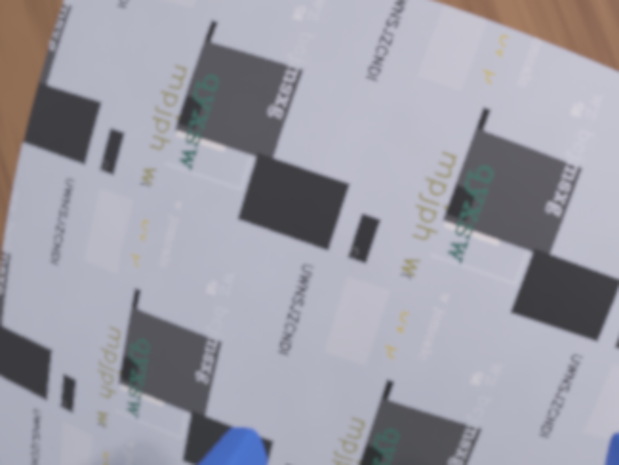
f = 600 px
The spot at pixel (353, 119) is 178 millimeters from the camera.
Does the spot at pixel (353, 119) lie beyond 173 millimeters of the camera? Yes
